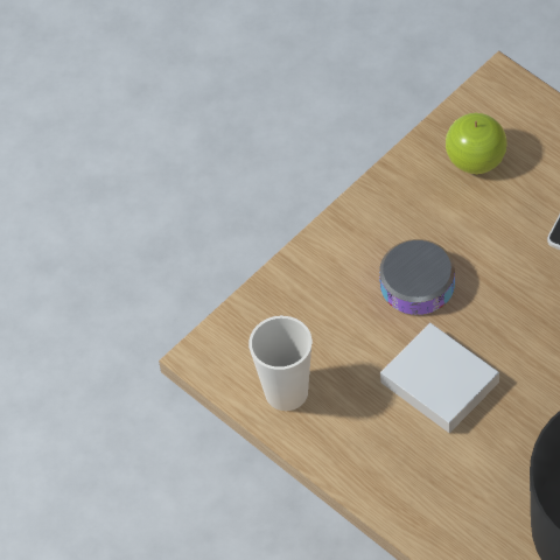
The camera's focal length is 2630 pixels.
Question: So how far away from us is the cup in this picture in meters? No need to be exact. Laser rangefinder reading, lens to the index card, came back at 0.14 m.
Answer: around 2.9 m

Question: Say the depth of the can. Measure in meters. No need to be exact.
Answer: around 3 m

